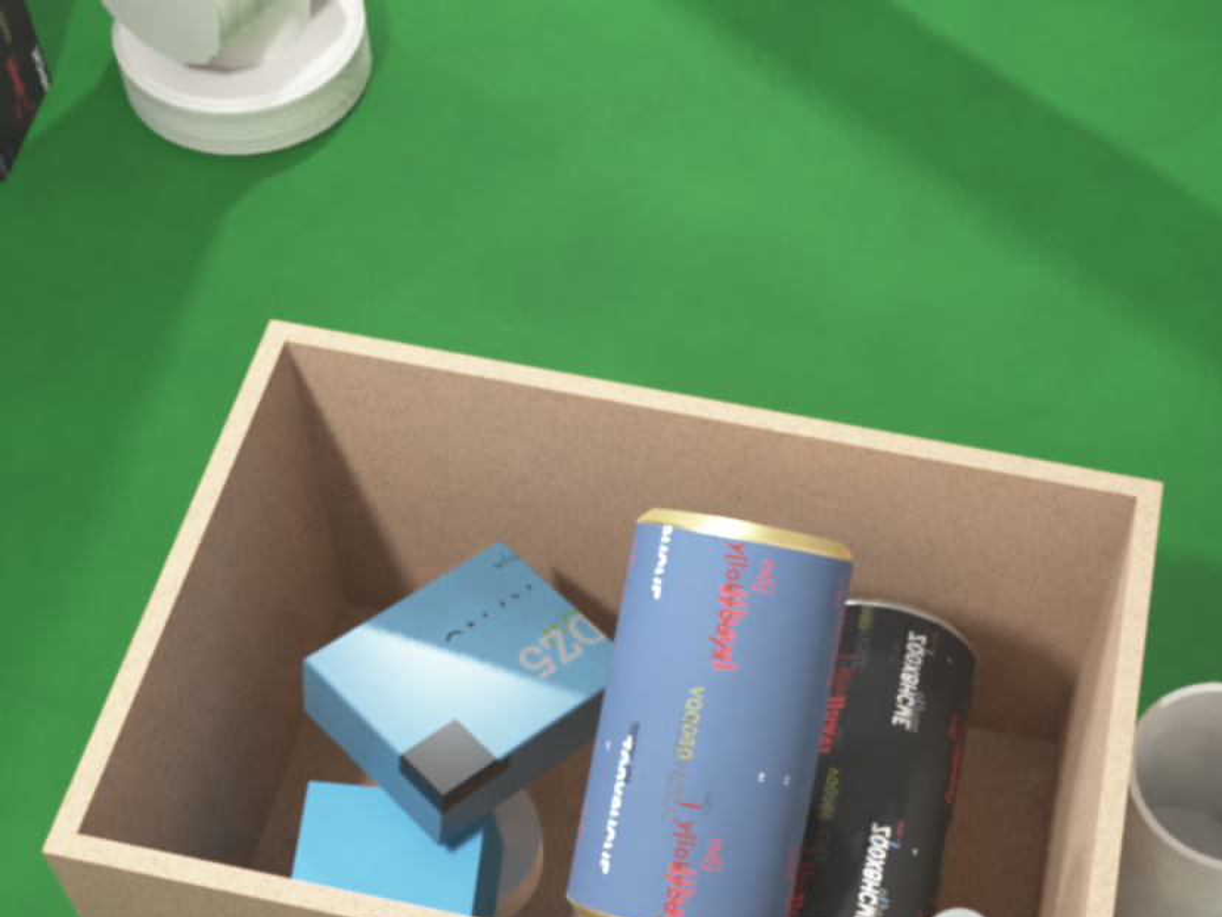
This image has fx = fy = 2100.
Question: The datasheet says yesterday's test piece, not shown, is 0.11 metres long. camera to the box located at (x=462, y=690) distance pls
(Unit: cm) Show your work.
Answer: Real span ≈ 9.0 cm
Edges: (357, 762), (577, 610)
Span in pixels = √((577 - 357)² + (762 - 610)²) = 267 px
Depth = focal length × real span / span in pixels = 2100 × 9.0 / 267 = 70.8 cm
